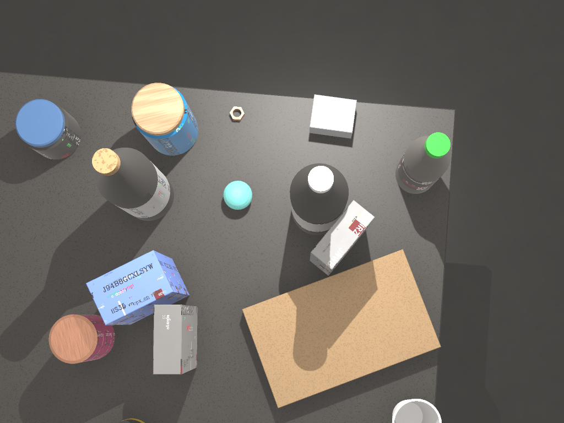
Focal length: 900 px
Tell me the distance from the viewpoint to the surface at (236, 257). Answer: about 133.5 centimeters
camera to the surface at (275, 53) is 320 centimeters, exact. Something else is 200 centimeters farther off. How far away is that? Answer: 520 centimeters
